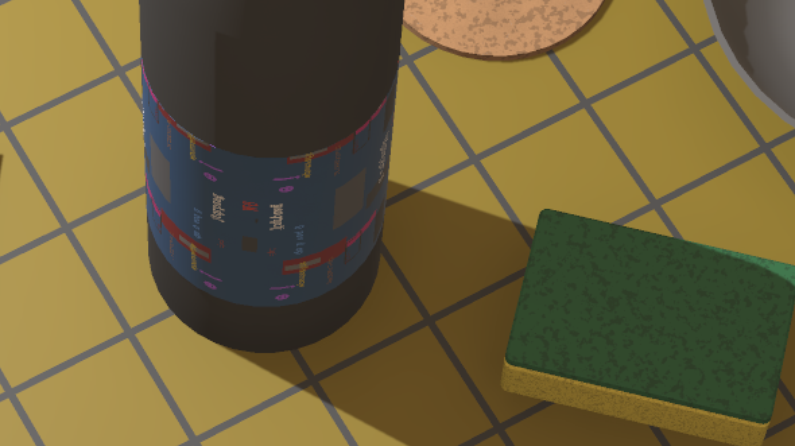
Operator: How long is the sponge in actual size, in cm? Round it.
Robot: 10 centimetres
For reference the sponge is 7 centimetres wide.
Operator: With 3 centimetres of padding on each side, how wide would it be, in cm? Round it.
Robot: 13 centimetres
